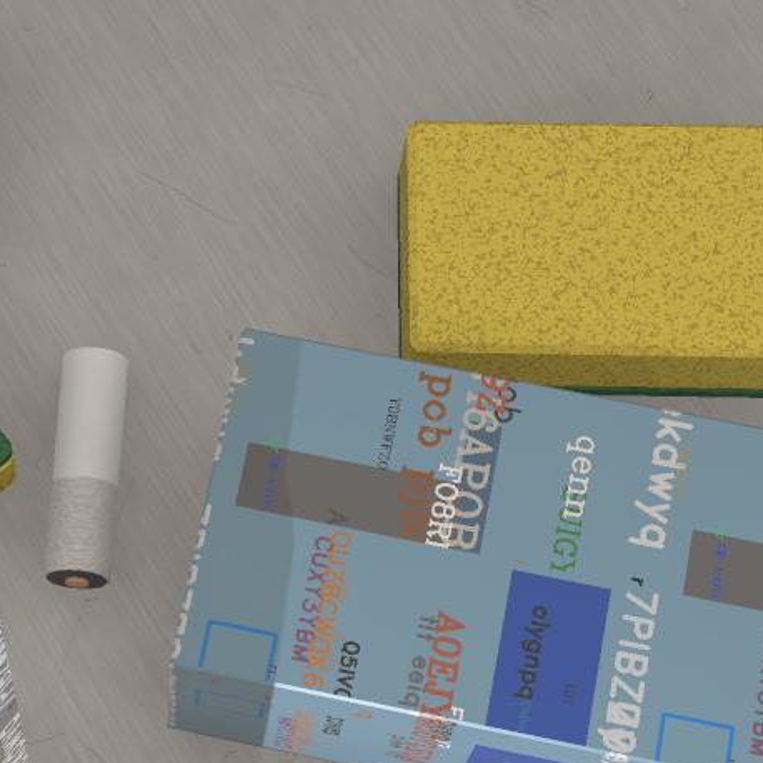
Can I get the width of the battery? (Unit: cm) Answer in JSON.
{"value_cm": 1.8}
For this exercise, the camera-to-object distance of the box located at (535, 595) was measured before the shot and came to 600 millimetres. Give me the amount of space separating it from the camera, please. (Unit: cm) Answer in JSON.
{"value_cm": 60}
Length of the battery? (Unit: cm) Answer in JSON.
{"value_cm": 6.7}
